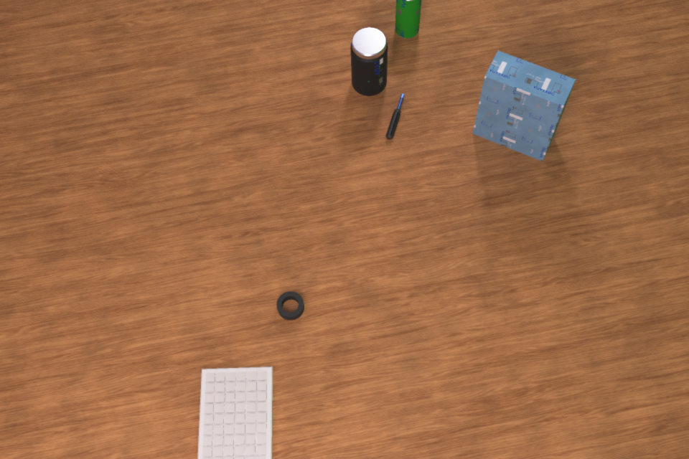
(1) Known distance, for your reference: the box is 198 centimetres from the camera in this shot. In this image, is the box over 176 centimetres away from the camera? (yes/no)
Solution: yes
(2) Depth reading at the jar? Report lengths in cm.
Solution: 210 centimetres
